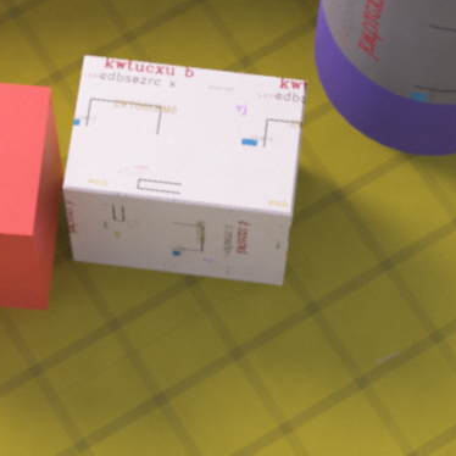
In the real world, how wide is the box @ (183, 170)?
6.7 centimeters
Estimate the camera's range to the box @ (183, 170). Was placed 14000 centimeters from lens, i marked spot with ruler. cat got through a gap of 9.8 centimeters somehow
I think there's been a mix-up: it looks like 55.6 centimeters, not 14000 centimeters.
